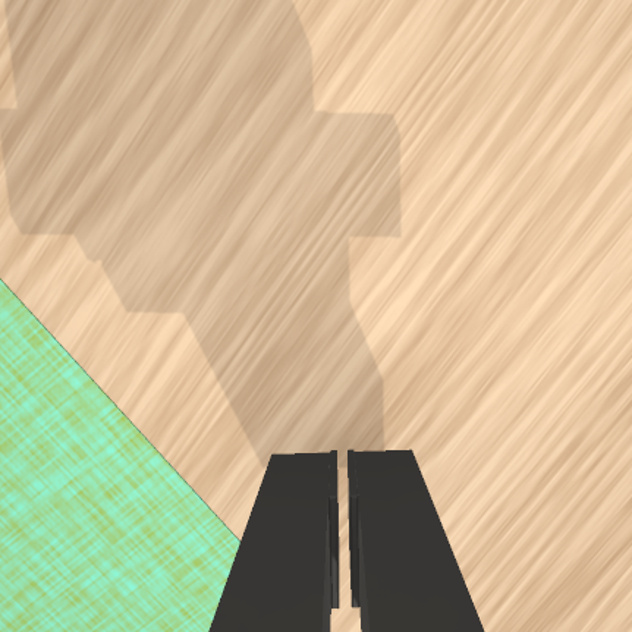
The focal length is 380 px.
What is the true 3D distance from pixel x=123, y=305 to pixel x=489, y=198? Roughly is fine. 0.1 m
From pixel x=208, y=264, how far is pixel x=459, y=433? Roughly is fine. 0.08 m
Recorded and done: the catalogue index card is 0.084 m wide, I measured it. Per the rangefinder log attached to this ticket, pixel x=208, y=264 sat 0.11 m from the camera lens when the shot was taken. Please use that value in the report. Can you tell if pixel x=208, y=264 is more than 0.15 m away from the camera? no
